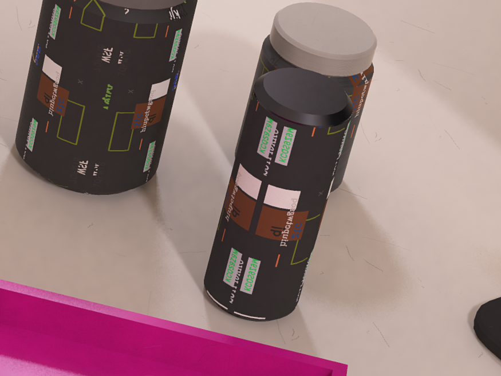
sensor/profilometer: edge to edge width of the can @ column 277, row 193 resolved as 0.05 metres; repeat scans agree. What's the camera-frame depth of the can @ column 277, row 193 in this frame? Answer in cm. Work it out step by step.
Real size: about 5.0 cm (from the question)
Edges: (229, 181), (325, 208)
Apparent size = sqrt((325 - 229)^2 + (208 - 181)^2) = 100 px
Focal length: about 2400 px
Distance from the camera = focal length * real size / apparent size = 2400 * 5.0 / 100 = 120.0 cm
